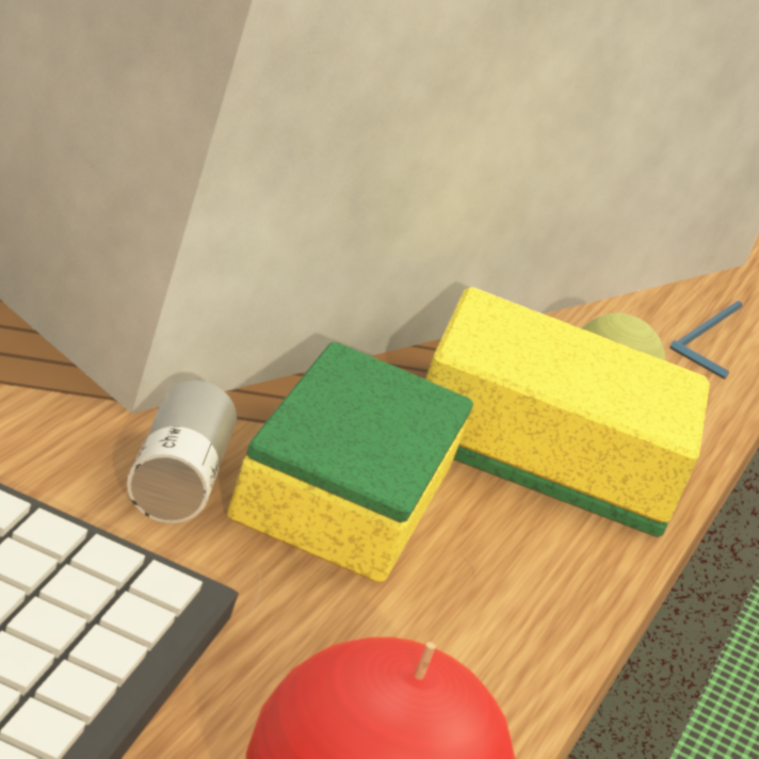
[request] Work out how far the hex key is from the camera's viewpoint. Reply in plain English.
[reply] Roughly 88 cm from the viewpoint.
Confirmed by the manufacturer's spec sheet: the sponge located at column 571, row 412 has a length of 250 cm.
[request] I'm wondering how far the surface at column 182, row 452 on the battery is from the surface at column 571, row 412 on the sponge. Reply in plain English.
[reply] My estimate is 15 cm.
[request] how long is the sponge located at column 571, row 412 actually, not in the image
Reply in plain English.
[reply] I think there's been a mix-up: it looks like 10 cm, not 250 cm.
